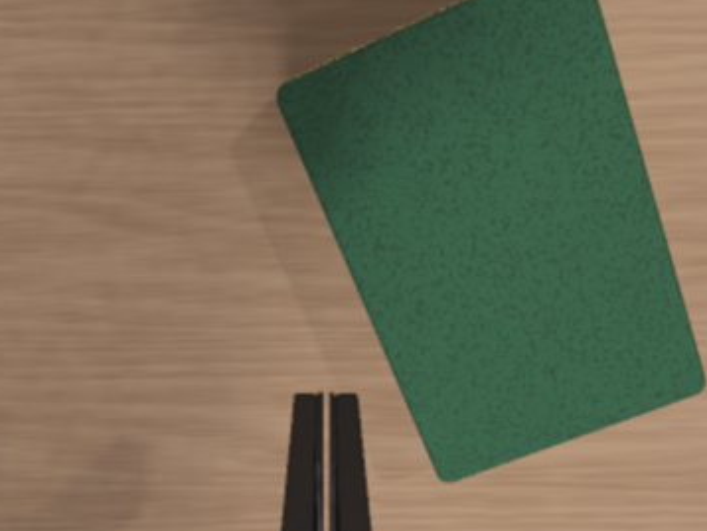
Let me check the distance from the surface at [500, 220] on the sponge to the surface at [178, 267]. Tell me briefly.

~8.7 cm

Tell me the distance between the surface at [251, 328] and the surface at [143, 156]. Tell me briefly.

Close to 5.5 cm.

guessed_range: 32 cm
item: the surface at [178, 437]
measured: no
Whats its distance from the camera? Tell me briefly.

Maybe 22.6 cm.

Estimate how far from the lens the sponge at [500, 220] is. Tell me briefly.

Maybe 18.4 cm.

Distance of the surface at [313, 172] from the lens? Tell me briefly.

17.9 cm or so.

